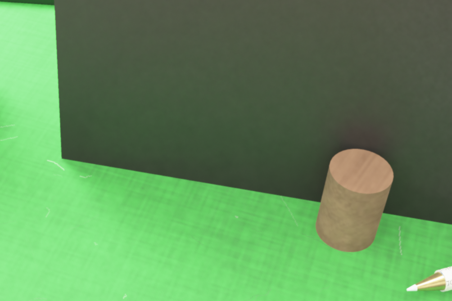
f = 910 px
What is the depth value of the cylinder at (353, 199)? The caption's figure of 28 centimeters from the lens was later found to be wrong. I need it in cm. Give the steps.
Actual span: about 6.5 cm
Edge pixels: (341, 250), (366, 150)
Span in the image = sqrt((366 - 341)^2 + (250 - 150)^2) = 103 px
Distance from the camera = focal length * actual span / span in the image = 910 * 6.5 / 103 = 57.4 cm
